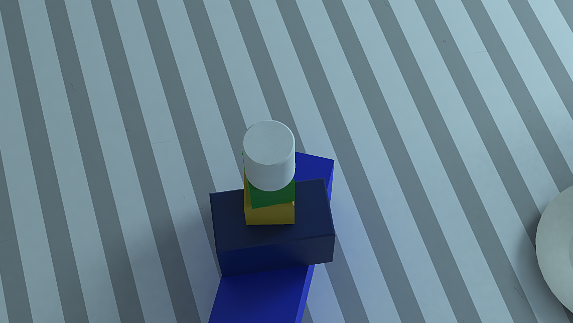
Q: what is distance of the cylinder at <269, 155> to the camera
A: 50.3 cm
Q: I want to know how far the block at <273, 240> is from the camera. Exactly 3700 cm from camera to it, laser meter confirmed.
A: I think there's been a mix-up: it looks like 58.7 cm, not 3700 cm.
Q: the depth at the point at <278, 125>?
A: 51.2 cm
